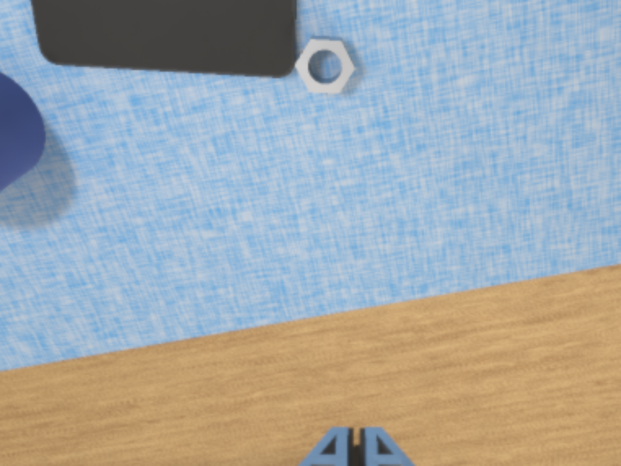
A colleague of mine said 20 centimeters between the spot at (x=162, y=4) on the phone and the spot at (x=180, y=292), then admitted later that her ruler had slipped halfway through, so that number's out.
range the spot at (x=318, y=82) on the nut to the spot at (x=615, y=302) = 133 centimeters
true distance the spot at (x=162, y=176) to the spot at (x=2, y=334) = 20 centimeters
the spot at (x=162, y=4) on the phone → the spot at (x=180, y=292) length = 21 centimeters
